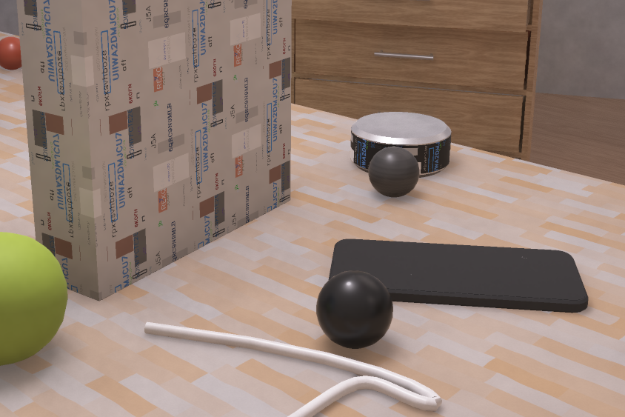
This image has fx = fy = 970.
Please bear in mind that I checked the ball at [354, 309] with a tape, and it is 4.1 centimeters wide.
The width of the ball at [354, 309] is 4.1 centimeters.
